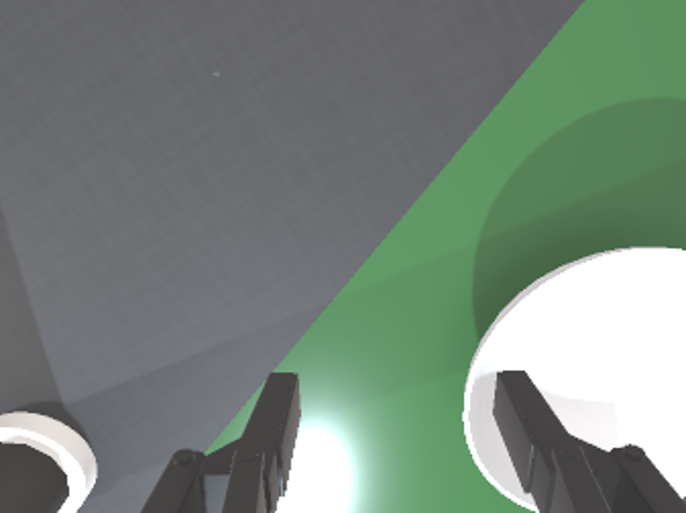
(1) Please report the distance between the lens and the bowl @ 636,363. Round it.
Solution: 0.34 m
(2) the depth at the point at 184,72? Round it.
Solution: 0.29 m
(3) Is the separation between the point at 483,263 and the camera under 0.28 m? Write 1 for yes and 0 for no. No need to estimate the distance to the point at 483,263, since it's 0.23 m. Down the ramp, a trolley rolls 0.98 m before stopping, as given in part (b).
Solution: 1
